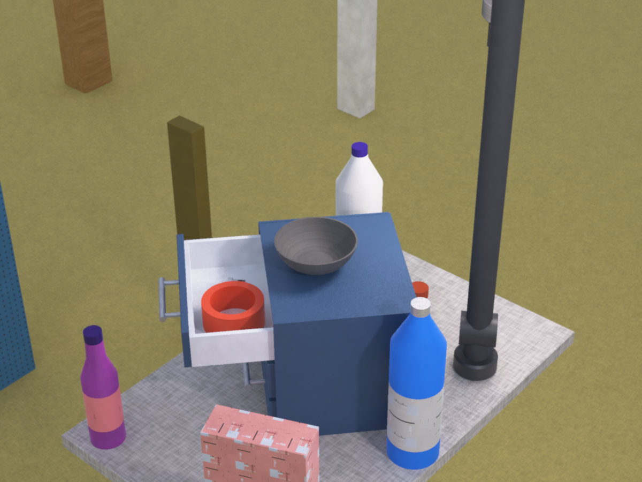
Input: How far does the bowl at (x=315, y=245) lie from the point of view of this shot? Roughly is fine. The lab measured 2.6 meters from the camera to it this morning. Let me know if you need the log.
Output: 2.6 meters.
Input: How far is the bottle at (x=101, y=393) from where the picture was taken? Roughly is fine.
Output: 2.5 meters.
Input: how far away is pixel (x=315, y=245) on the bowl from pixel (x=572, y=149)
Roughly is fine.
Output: 3.3 meters.
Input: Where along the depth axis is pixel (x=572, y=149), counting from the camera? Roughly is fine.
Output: 5.7 meters.
